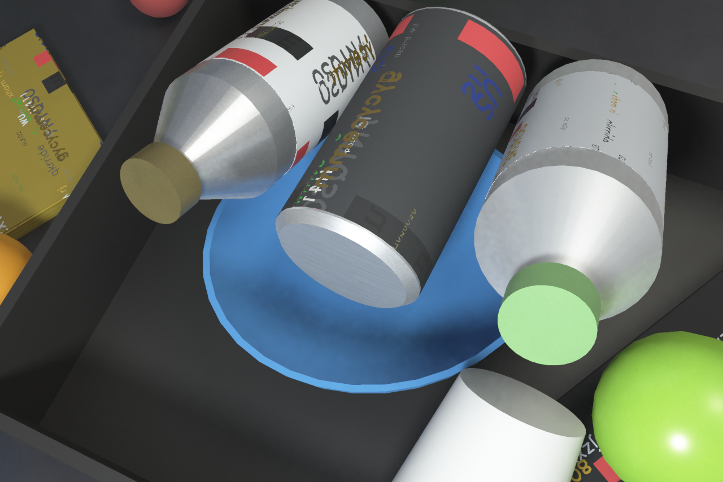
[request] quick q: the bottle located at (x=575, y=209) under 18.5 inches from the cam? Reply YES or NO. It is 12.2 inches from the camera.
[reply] YES
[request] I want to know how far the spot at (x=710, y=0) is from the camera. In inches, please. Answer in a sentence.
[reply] Relative to the camera, the spot at (x=710, y=0) sits at a depth of 21.7 inches.
